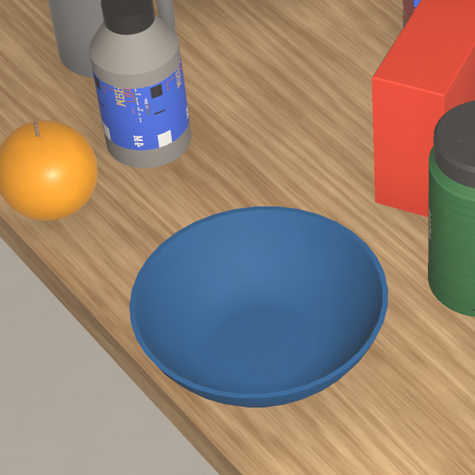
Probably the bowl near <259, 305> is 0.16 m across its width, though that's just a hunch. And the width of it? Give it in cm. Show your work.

Depth ≈ 91.2 cm
Edges: (129, 306), (387, 306)
Size in the image = 387 − 129 = 258 px
Focal length ≈ 1700 px
Physical size = depth × size in the image ÷ focal length = 91.2 × 258 ÷ 1700 = 13.8 cm
